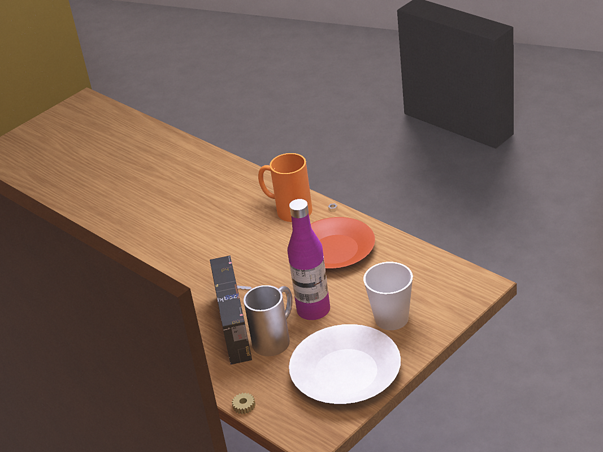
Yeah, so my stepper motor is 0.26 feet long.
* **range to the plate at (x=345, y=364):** 6.3 feet
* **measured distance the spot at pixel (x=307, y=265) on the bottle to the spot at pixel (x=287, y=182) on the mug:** 1 foot
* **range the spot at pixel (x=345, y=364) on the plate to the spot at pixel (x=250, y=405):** 0.6 feet
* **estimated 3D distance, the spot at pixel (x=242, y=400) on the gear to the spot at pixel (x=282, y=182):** 1.6 feet
